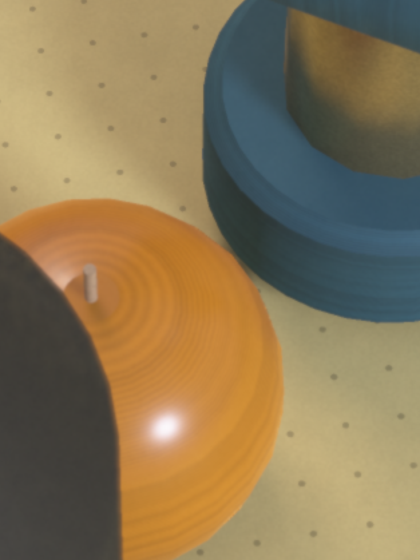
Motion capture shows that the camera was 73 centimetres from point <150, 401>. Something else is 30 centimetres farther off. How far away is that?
103 centimetres.
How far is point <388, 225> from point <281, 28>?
Roughly 7.1 centimetres.
